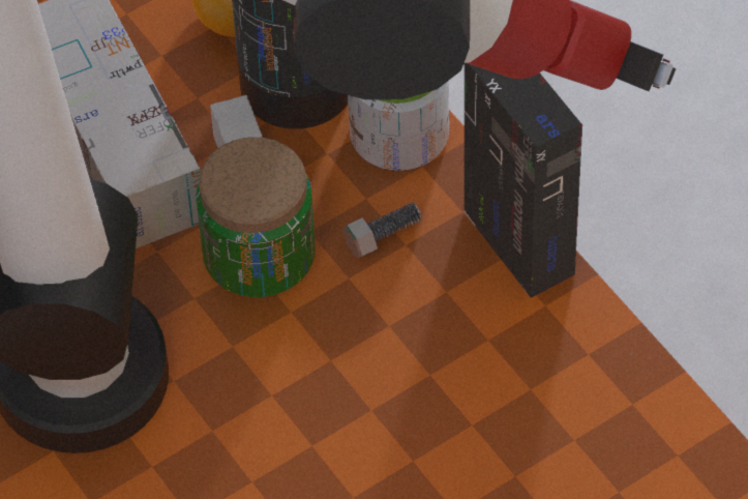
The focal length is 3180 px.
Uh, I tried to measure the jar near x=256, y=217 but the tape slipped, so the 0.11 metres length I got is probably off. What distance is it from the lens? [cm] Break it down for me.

Physical size ≈ 11.8 cm
Edges: (247, 138), (265, 296)
Size in pixels = √((265 - 247)² + (296 - 138)²) = 159 px
Distance = focal length × physical size / size in pixels = 3180 × 11.8 / 159 = 236.0 cm
